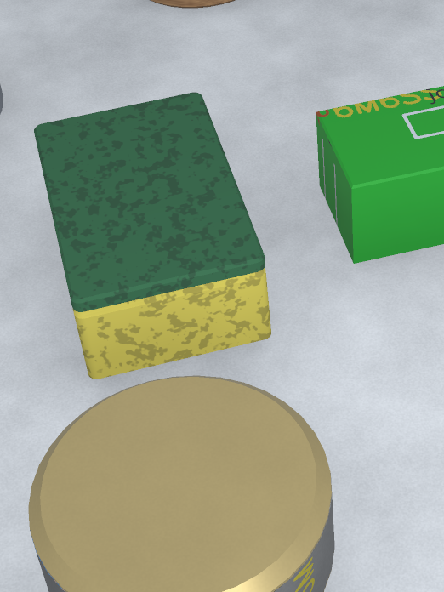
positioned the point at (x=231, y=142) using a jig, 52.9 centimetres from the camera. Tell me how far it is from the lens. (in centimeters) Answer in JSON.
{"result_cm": 52.9}

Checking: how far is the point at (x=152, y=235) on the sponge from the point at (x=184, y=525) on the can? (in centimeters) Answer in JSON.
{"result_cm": 11.4}

